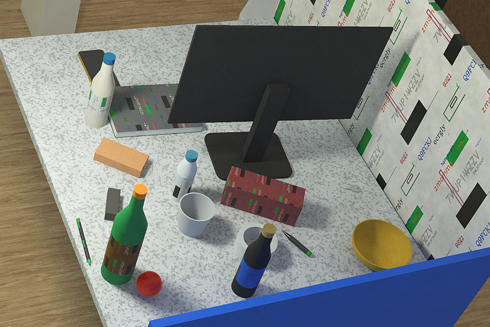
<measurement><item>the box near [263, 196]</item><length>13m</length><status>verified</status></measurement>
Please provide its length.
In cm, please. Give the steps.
13m can't be right, so I'll go by the picture.
Distance from the camera ≈ 256.3 cm
Opposite edges: (225, 184), (302, 208)
Apparent size = √((302 − 225)² + (208 − 184)²) = 81 px
Focal length ≈ 1010 px
True size = distance from the camera × apparent size / focal length = 256.3 × 81 / 1010 = 20.6 cm
